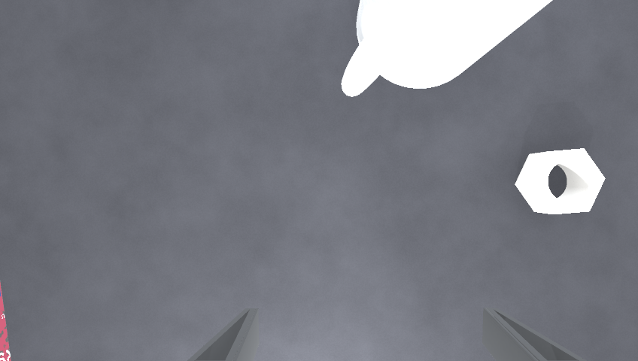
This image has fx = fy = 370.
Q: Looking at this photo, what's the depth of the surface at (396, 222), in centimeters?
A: 24.7cm.
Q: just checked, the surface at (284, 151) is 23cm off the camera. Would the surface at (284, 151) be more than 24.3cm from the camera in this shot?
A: Nope.
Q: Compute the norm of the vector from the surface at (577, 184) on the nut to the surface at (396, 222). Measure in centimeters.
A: 10.8cm.
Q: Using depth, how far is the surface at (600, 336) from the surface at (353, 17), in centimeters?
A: 24.8cm.
